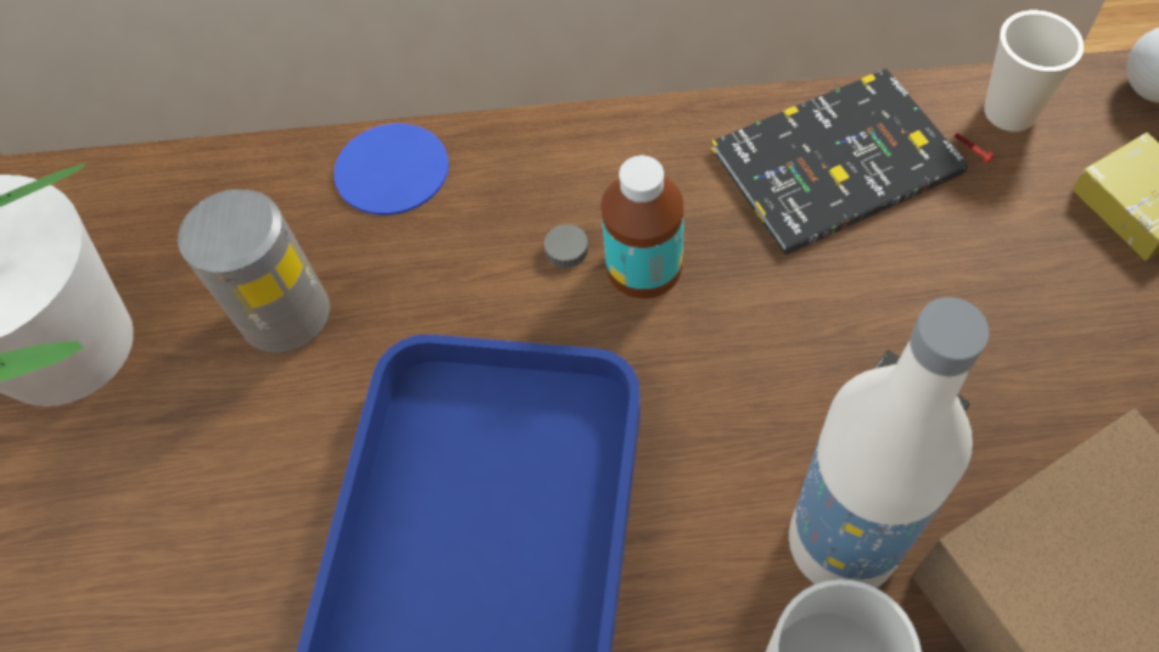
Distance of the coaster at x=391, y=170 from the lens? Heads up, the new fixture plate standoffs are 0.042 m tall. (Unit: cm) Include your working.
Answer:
Physical size: about 9.2 cm
Endpoints: (335, 169), (447, 169)
Size in pixels = 447 - 335 = 112 px
Focal length: about 1010 px
Depth = focal length * physical size / size in pixels = 1010 * 9.2 / 112 = 83.0 cm
